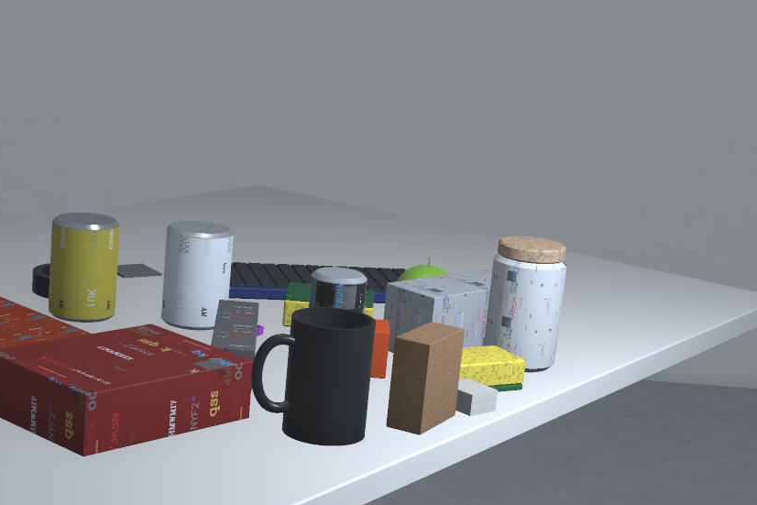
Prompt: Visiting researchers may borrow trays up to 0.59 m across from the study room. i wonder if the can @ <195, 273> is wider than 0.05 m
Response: Yes

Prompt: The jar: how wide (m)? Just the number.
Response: 0.08

